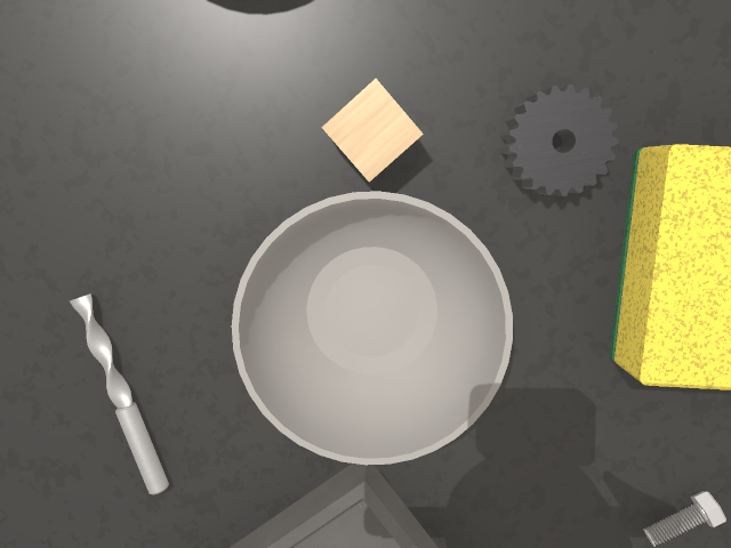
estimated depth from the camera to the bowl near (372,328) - 31.1 cm
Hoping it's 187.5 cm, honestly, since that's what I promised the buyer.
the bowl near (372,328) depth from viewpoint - 31.1 cm
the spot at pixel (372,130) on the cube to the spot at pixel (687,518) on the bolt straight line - 24.7 cm
